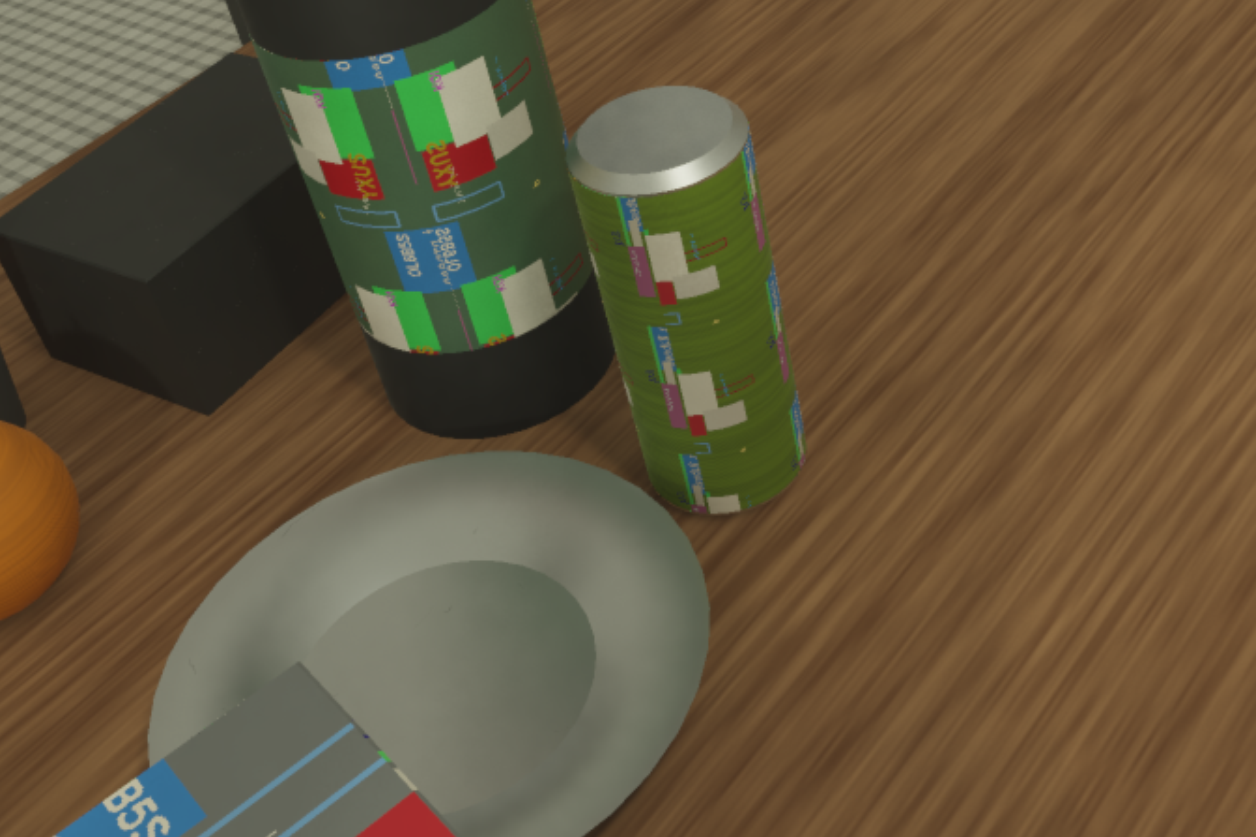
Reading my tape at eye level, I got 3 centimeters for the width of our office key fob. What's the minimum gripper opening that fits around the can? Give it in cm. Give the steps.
Distance ≈ 48.4 cm
Endpoints: (607, 316), (776, 285)
Apparent size = √((776 − 607)² + (316 − 285)²) = 172 px
Focal length ≈ 1650 px
Actual size = distance × apparent size / focal length = 48.4 × 172 / 1650 = 5.0 cm
